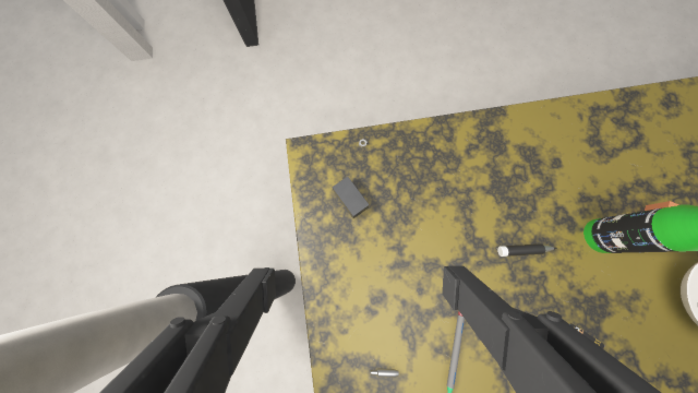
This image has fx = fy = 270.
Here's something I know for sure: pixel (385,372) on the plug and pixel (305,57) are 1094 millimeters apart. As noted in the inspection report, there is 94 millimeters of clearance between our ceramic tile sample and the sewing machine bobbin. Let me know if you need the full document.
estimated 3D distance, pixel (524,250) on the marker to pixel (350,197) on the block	242 millimeters
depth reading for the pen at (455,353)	341 millimeters
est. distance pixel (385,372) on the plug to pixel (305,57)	1094 millimeters
